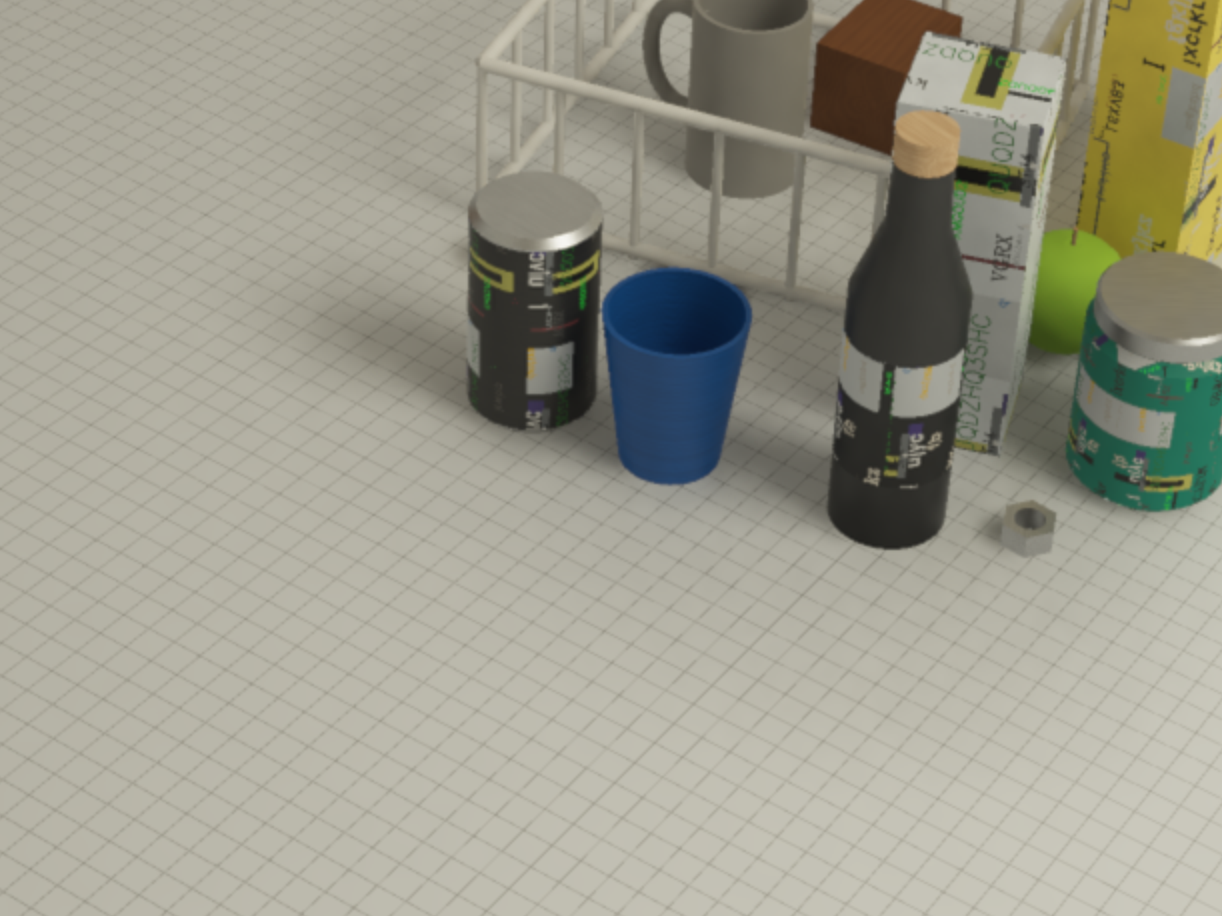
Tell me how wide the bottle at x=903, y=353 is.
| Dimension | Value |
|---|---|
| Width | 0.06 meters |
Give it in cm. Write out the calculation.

Real size = 6.0 cm, as given
So the width is 6.0 cm.
